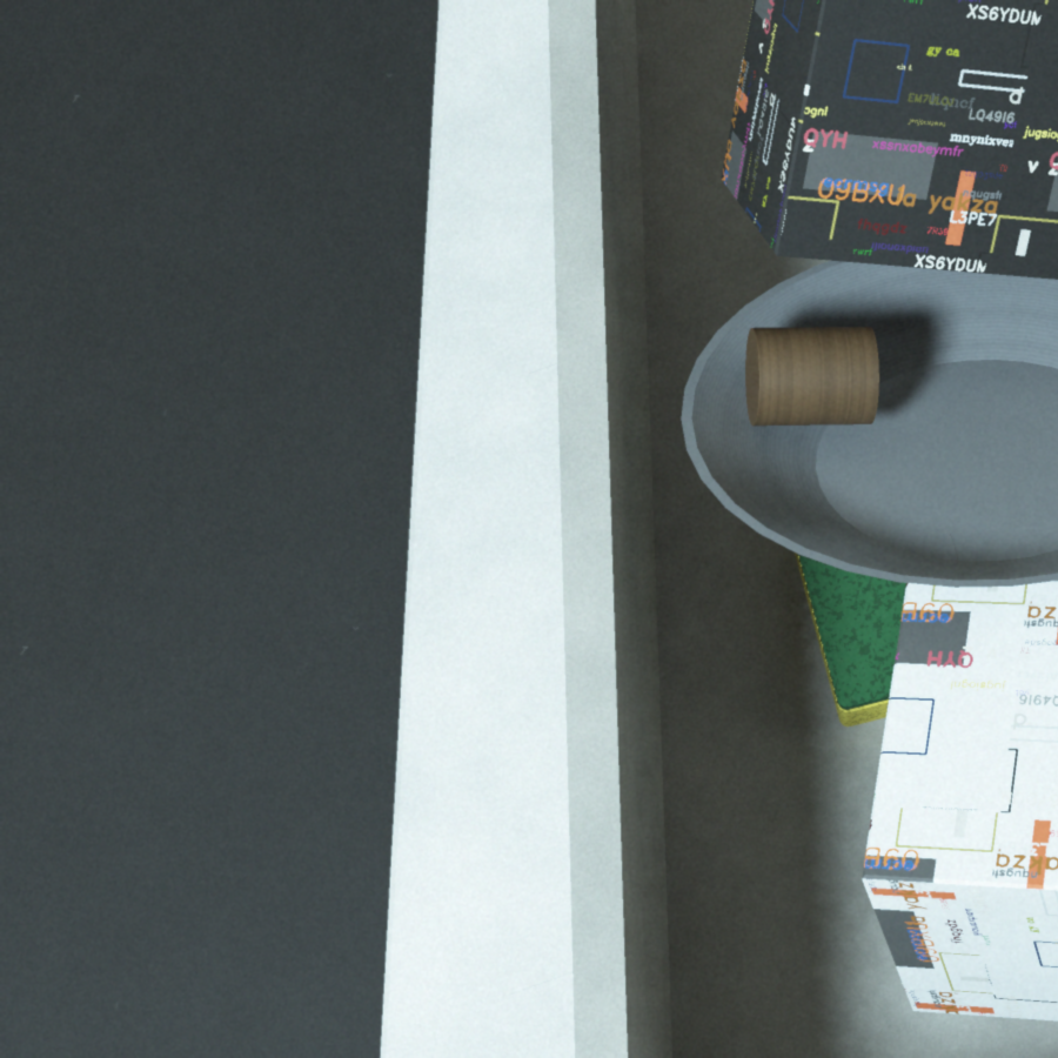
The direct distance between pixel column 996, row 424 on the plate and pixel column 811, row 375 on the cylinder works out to 0.062 m.
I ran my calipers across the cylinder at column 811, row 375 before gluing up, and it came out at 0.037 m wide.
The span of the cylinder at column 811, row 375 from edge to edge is 0.037 m.
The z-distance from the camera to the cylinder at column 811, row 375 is 0.847 m.
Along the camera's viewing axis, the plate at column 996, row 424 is 0.874 m out.
